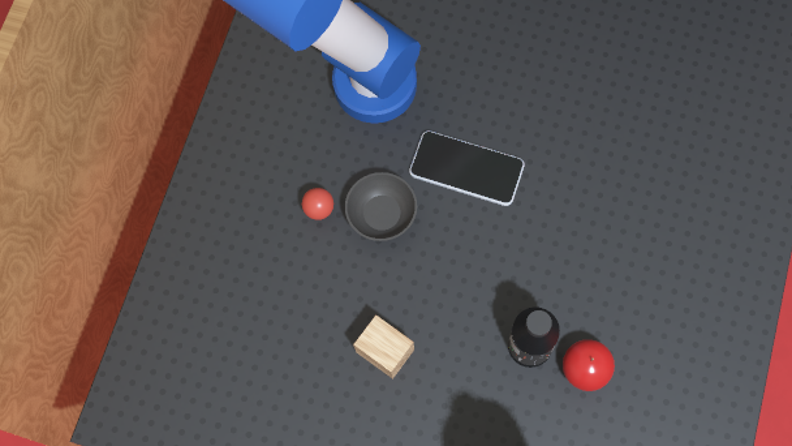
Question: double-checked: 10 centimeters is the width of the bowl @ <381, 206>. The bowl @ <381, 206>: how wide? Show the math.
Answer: Real span = 10.0 cm (as stated)
There's nothing to calculate: the width is 10.0 cm.
